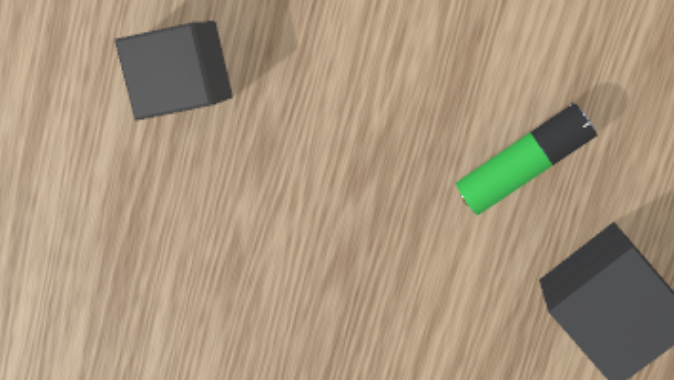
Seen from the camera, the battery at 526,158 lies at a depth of 0.38 m.
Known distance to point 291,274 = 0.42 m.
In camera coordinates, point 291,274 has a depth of 0.42 m.
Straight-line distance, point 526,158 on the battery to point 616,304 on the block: 0.07 m.
